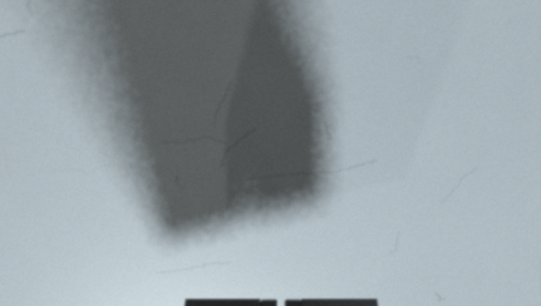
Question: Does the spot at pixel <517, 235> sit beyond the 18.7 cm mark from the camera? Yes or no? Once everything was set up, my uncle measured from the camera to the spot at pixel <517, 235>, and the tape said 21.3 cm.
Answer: Yes

